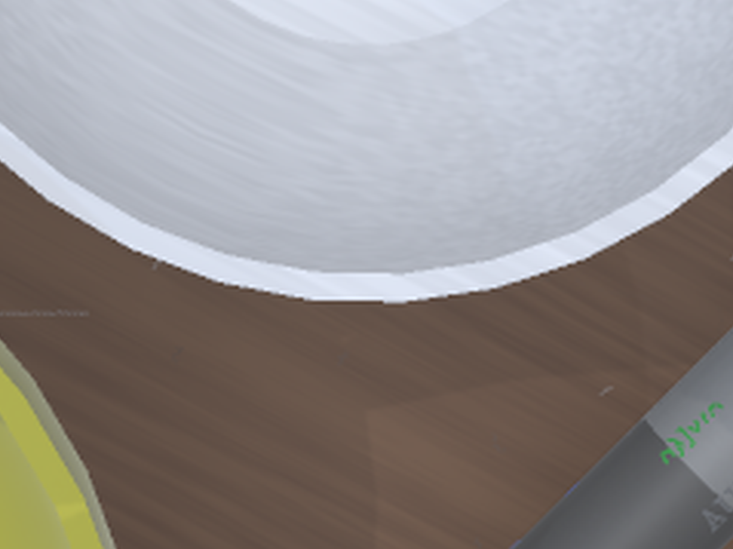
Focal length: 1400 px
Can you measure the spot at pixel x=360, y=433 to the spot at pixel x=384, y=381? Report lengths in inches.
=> Approximately 0.3 inches.
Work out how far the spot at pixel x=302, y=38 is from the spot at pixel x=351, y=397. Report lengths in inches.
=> Approximately 1.9 inches.
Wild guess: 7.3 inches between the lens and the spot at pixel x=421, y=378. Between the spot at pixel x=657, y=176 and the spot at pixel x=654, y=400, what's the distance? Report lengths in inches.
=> Approximately 2 inches.
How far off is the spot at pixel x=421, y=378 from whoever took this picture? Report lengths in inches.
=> Approximately 7.5 inches.
